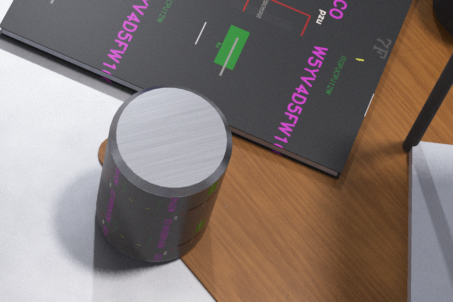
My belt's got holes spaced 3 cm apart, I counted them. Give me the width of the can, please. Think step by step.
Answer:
Depth ≈ 98.3 cm
Edges: (105, 154), (218, 192)
Span in the image = √((218 - 105)² + (192 - 154)²) = 119 px
Focal length ≈ 1640 px
Real span = depth × span in the image / focal length = 98.3 × 119 / 1640 = 7.1 cm
